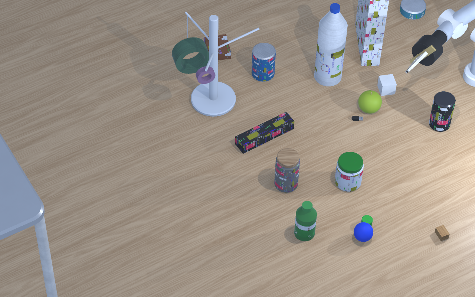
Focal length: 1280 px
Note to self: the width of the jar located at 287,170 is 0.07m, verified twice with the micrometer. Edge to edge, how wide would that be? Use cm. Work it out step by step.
Real span = 7.0 cm (your figure)
Answer: 7.0 cm
